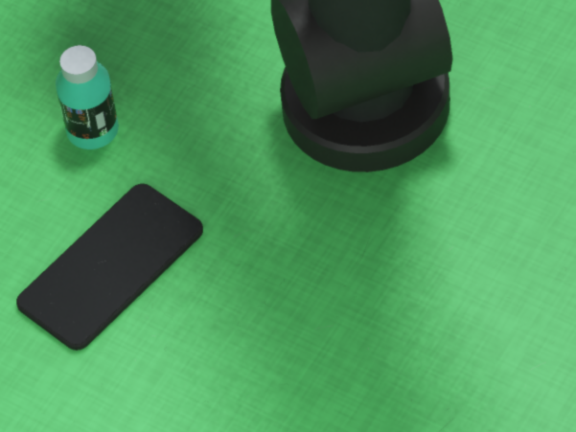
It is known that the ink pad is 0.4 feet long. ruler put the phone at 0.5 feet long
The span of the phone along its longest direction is 0.5 feet.
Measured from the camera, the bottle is 7.2 feet away.
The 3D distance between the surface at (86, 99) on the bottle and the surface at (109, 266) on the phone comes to 0.5 feet.
